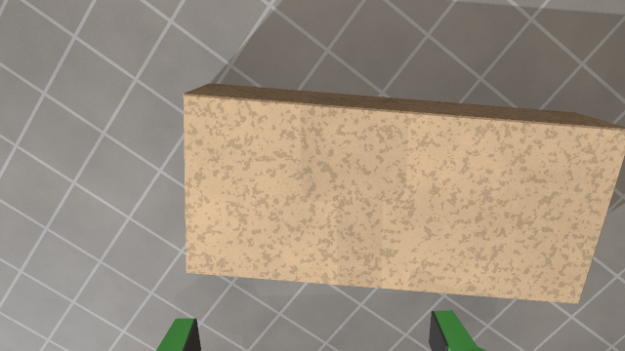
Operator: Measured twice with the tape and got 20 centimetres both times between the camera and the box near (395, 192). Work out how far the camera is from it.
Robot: 20 centimetres
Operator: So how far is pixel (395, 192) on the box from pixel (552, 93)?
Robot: 10.9 centimetres
